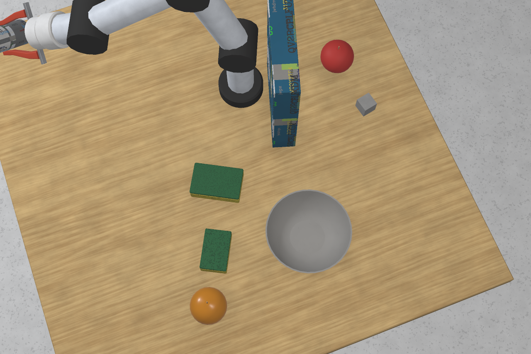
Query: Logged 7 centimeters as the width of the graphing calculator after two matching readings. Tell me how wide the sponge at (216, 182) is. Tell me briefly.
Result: Looks like 7 centimeters.
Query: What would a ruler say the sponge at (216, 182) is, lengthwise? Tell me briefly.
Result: Estimated 11 centimeters.
